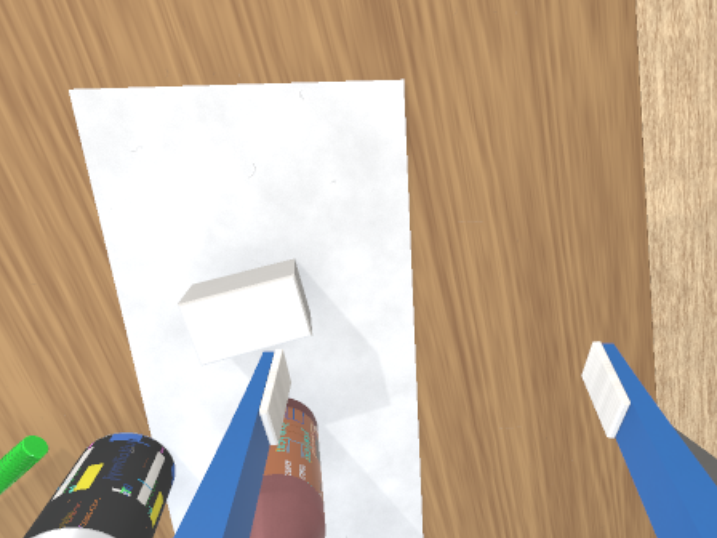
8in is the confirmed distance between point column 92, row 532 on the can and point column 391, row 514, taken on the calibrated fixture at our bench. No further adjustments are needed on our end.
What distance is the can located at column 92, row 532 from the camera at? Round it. The depth is 9in.
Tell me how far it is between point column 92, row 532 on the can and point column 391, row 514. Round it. Based on your figure, 8in.
